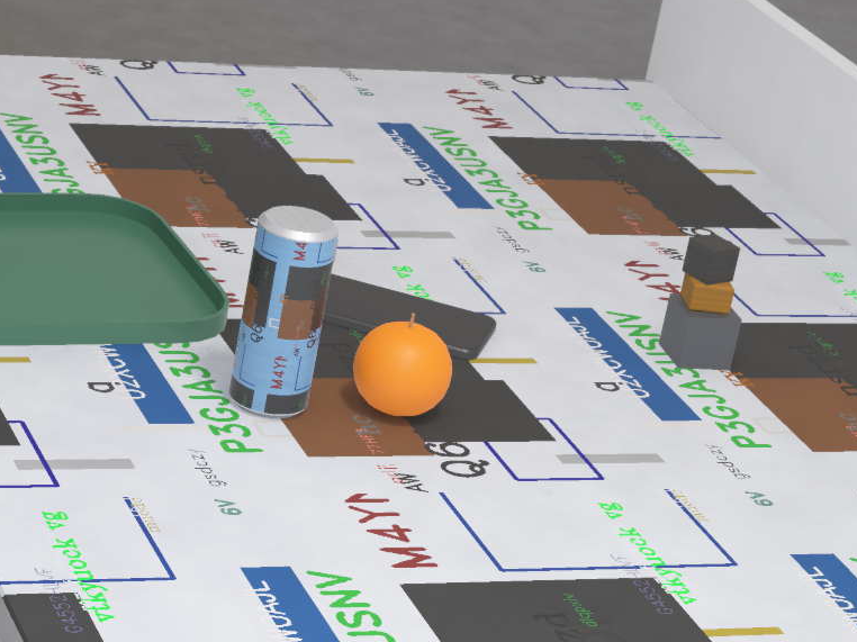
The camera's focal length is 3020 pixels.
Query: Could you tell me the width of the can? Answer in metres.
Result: Around 0.05 m.
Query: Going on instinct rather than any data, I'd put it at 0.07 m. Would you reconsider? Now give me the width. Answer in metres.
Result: Around 0.05 m.
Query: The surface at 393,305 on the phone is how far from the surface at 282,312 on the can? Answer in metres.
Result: Around 0.24 m.
